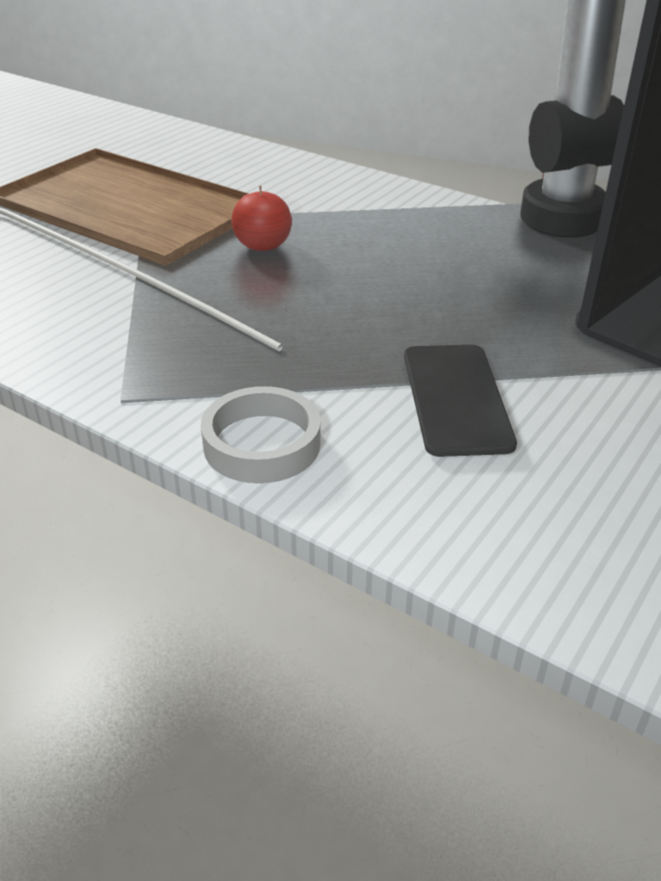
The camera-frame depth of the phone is 73.1cm.
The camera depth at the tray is 104.9cm.
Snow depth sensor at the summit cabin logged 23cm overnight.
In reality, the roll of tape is 9.1cm wide.
